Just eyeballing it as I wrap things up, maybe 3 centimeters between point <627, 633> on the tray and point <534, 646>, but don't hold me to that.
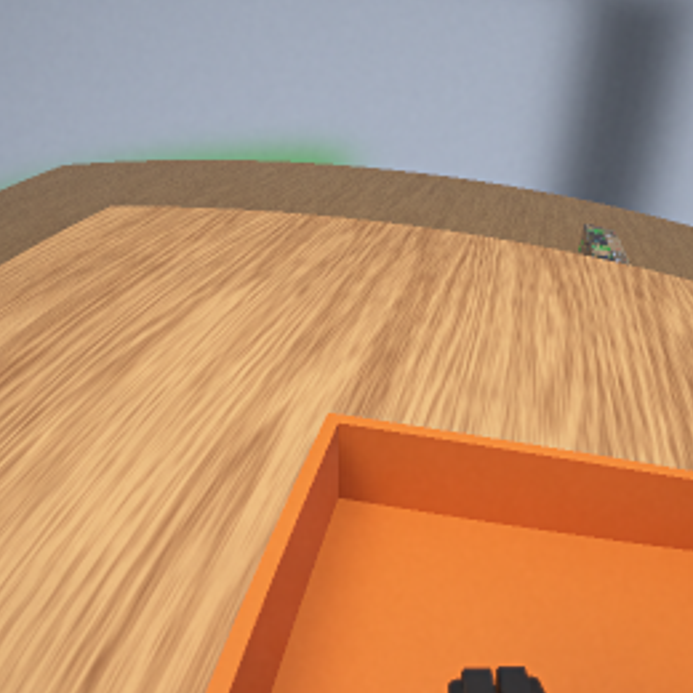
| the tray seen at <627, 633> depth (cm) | 17 |
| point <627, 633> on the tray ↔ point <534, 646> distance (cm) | 4 |
